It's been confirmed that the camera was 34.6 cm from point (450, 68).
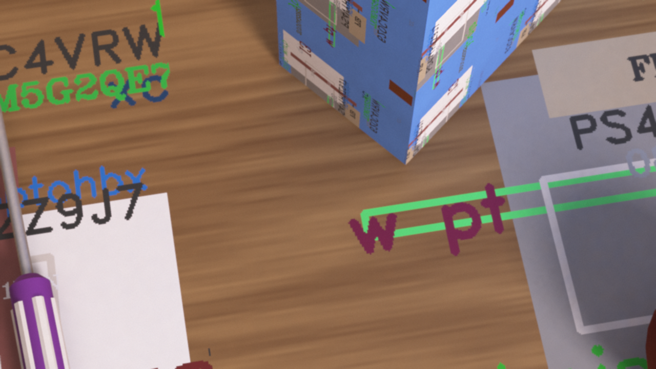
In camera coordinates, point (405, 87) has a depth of 33.7 cm.
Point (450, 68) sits 34.6 cm from the camera.
